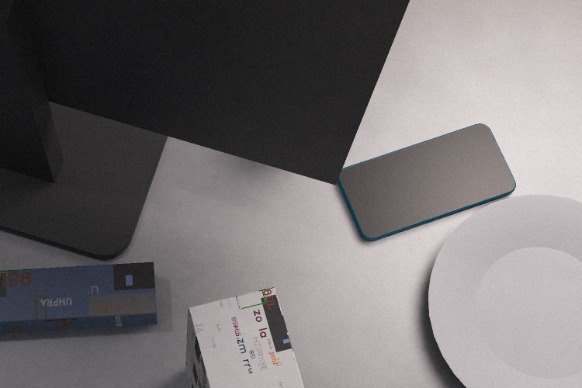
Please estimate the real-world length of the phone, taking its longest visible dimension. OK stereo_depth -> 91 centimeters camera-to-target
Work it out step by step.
Depth = 91.0 cm (as stated)
Endpoints: (348, 208), (502, 155)
Size in pixels = √((502 − 348)² + (208 − 155)²) = 163 px
Focal length ≈ 990 px
True size = depth × size in pixels / focal length = 91.0 × 163 / 990 = 15.0 cm
